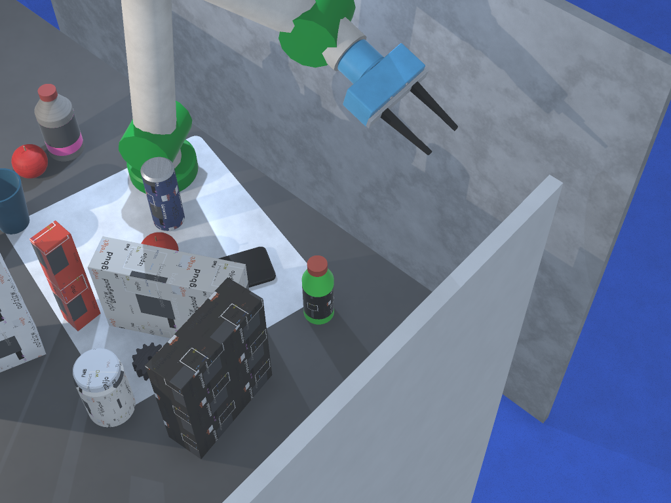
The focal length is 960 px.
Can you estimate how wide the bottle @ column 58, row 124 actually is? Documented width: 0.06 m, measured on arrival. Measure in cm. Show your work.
Physical size = 6.0 cm (your figure)
Answer: 6.0 cm
